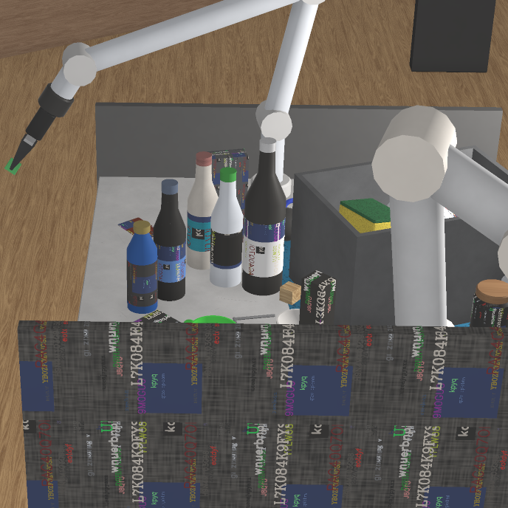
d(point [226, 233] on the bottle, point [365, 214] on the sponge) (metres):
0.27
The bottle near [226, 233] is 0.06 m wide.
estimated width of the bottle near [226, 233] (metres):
0.06
